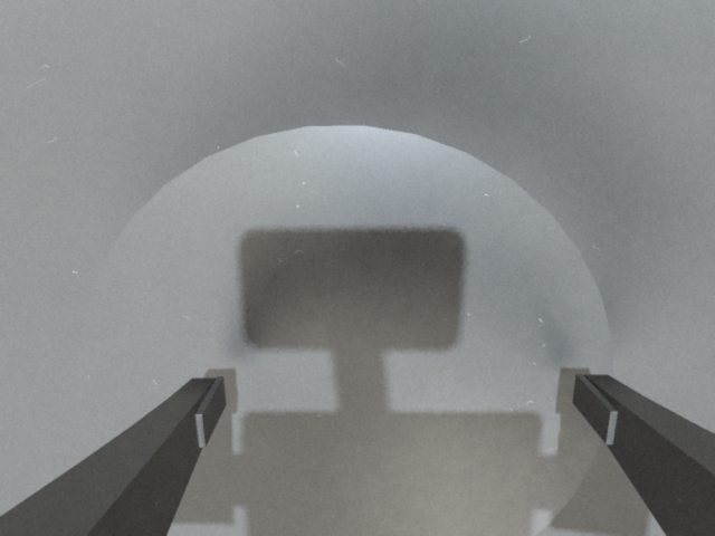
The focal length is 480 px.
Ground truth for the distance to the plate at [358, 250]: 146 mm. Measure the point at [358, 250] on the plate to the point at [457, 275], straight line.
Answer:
about 32 mm
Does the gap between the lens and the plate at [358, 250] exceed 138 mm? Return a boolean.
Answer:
true
